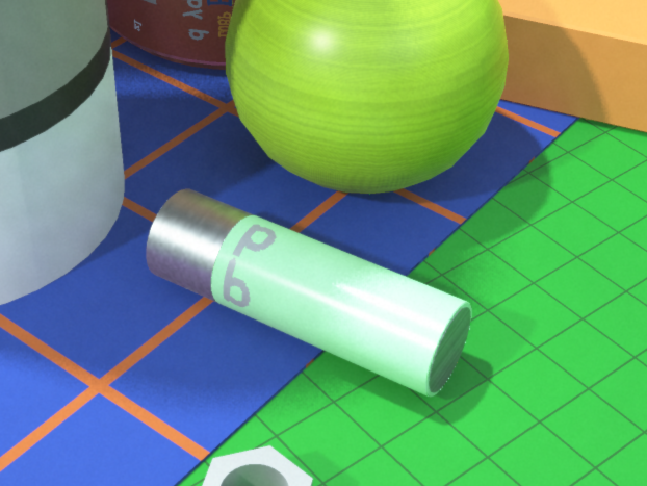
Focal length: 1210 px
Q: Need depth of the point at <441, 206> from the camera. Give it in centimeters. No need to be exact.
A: I'd estimate 30 centimetres.
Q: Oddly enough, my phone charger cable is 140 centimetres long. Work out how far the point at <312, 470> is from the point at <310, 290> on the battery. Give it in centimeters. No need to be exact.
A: About 4 centimetres, straight-line.
